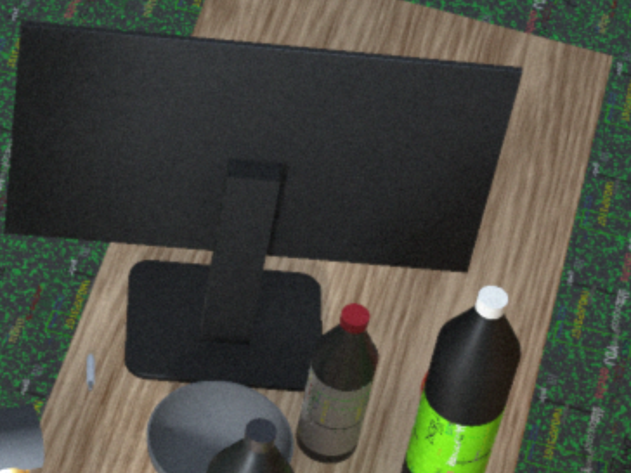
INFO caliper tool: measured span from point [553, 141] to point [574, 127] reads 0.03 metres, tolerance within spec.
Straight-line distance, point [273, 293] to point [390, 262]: 0.14 metres.
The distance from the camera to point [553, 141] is 2.63 metres.
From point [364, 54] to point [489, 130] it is 0.13 metres.
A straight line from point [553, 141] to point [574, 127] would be 0.03 metres long.
